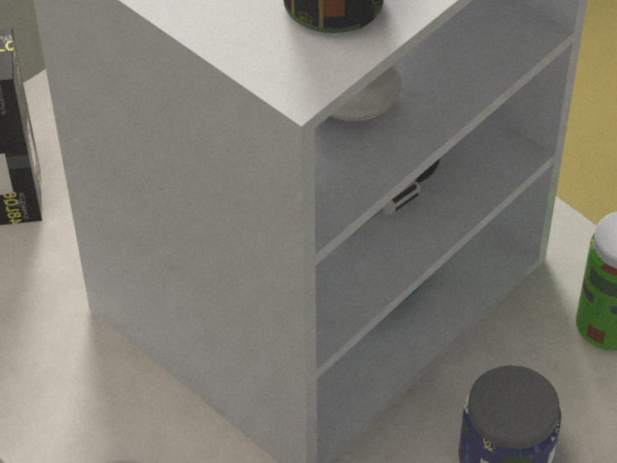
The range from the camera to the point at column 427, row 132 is 4.6 feet.
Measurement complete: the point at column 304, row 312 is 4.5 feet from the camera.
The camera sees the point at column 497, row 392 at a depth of 5 feet.
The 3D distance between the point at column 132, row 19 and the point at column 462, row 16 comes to 1.1 feet.
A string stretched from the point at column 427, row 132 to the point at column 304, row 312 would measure 0.6 feet.
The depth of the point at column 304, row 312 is 4.5 feet.
